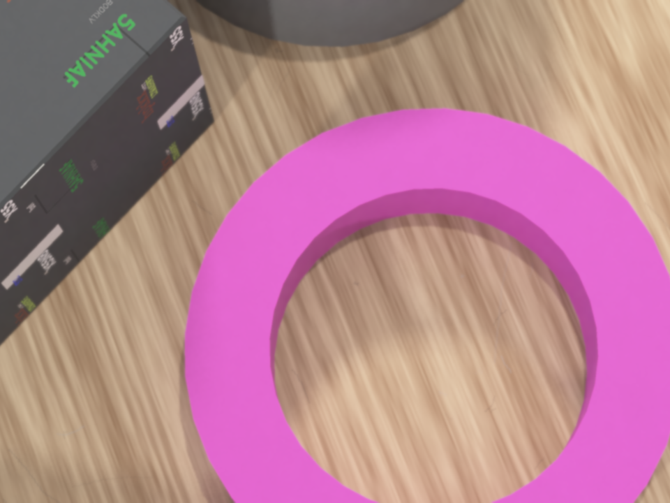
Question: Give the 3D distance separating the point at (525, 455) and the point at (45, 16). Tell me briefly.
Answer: Roughly 15.5 cm.

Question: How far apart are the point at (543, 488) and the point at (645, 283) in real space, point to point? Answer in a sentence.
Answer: I'd say 5.4 cm.

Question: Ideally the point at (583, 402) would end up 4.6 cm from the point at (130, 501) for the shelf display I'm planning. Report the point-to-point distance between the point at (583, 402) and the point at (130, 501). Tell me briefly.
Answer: Roughly 11.1 cm in a straight line.

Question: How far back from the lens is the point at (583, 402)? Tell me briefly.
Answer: Estimated at 46.7 cm.

